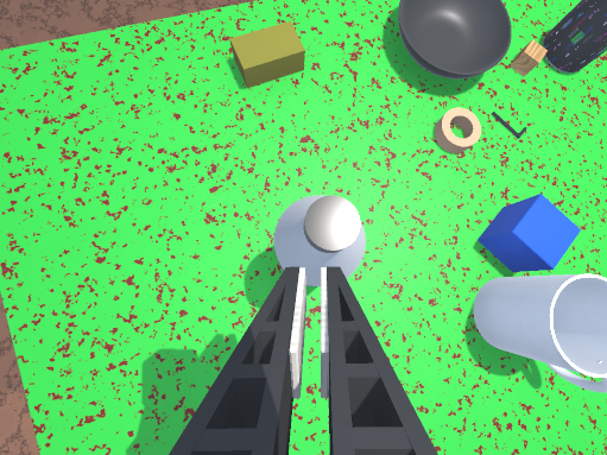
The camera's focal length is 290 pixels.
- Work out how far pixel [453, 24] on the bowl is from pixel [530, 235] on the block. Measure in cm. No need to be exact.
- A straight line from pixel [453, 24] on the bowl to pixel [530, 235] on the block would be 33 cm long.
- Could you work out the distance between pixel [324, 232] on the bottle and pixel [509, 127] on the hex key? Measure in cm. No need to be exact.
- The 3D distance between pixel [324, 232] on the bottle and pixel [509, 127] on the hex key comes to 39 cm.
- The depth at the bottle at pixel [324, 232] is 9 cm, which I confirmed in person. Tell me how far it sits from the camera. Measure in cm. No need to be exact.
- The depth of the bottle at pixel [324, 232] is 9 cm.
